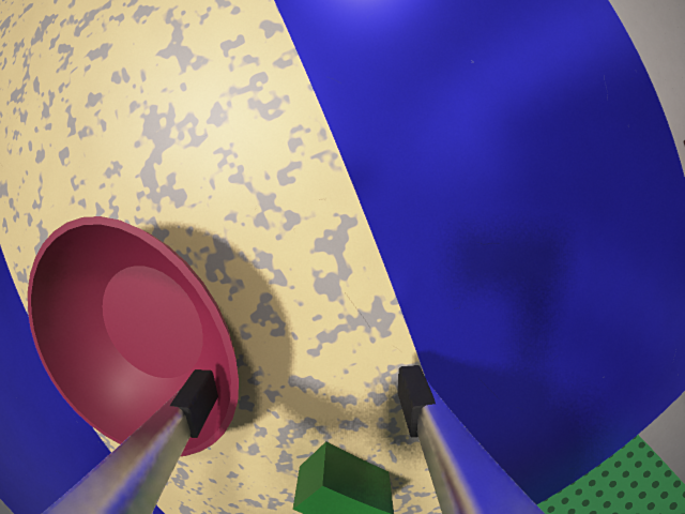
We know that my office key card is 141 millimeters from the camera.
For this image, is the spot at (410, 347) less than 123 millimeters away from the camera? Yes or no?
no
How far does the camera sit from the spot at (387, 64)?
125 millimeters
